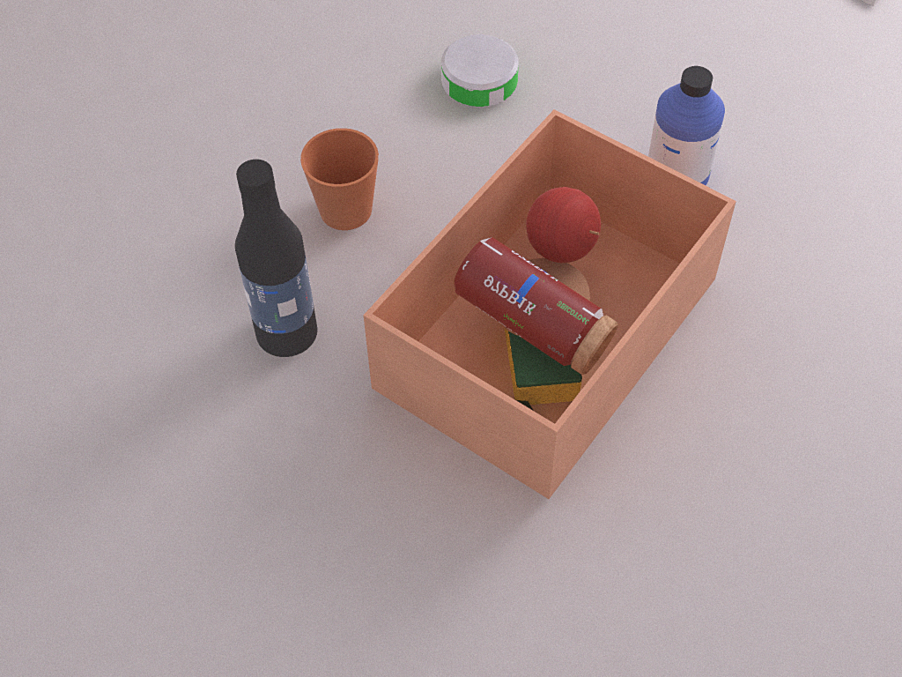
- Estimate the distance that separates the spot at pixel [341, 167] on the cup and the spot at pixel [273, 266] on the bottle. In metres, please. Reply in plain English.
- Approximately 0.237 m.
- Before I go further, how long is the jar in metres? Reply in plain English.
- My estimate is 0.147 m.
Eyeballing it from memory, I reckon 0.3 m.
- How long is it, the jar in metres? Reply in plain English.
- 0.147 m, roughly.
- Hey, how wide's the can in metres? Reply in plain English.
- Around 0.082 m across.
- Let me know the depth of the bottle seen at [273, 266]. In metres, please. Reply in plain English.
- I'd say 1.116 m.
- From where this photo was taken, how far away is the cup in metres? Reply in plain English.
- 1.321 m.
